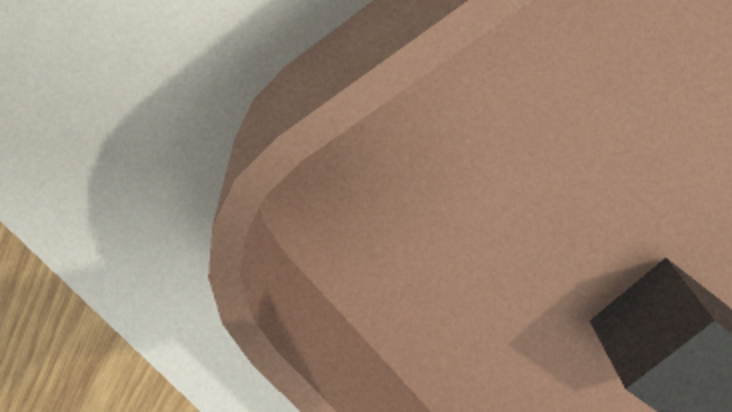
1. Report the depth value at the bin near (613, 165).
8.8 inches.
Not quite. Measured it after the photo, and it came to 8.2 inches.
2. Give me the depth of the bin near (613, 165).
8.2 inches.
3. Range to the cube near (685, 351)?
8 inches.
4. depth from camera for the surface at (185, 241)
8.5 inches.
